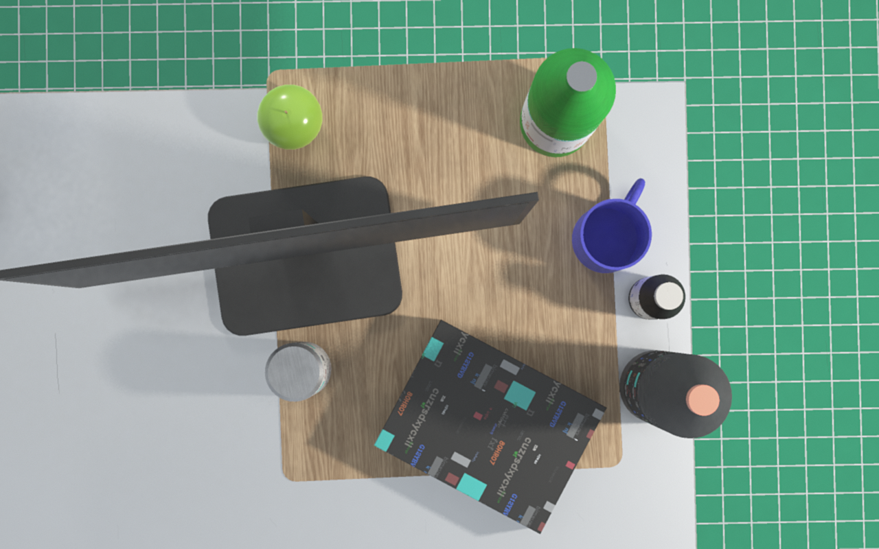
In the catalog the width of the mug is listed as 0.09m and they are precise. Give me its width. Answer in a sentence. The mug measures 0.09m across.
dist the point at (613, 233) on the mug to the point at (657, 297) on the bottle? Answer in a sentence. From the point at (613, 233) on the mug to the point at (657, 297) on the bottle it is 0.16m.
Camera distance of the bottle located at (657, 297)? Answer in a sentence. The distance from the camera to the bottle located at (657, 297) is 1.5m.
